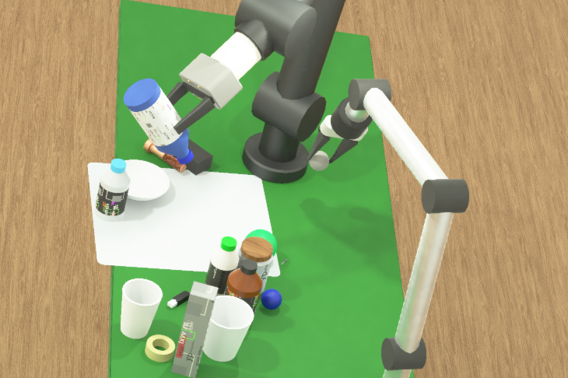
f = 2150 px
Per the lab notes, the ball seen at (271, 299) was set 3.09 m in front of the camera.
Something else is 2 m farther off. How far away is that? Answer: 5.09 m
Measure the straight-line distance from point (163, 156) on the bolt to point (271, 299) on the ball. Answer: 0.35 m
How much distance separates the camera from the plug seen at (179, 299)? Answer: 3.07 m
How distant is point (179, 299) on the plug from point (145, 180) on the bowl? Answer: 0.28 m
